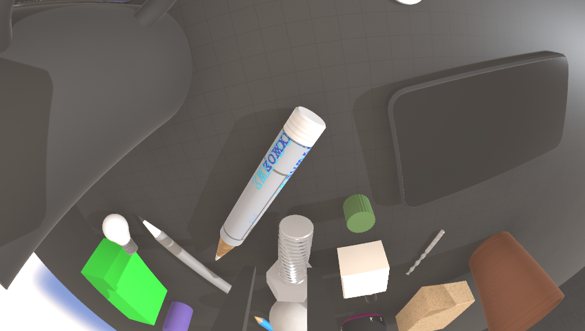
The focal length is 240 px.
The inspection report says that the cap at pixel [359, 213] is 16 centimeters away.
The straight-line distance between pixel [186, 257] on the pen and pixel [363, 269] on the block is 17 centimeters.
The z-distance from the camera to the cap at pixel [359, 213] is 16 centimeters.
